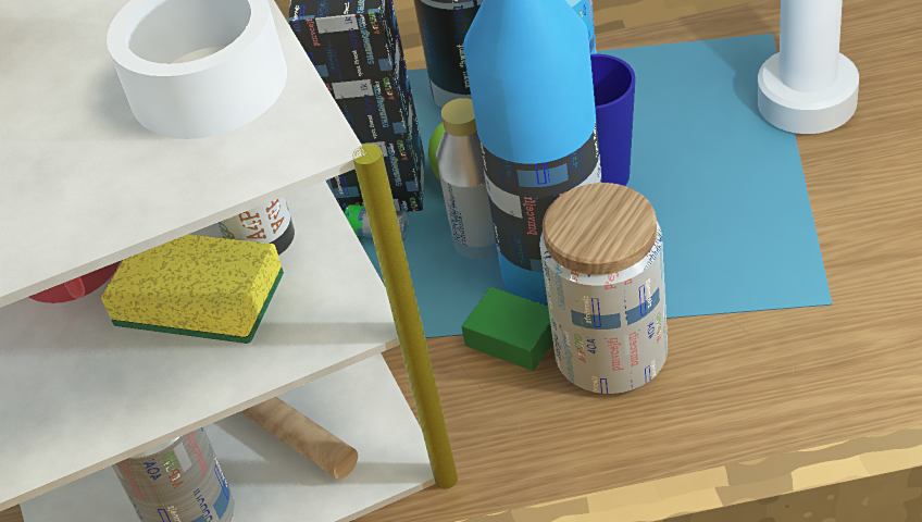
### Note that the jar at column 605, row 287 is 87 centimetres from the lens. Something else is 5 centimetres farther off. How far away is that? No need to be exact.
That comes to 92 centimetres.

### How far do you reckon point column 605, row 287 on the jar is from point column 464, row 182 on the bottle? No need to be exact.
It comes to 16 centimetres.

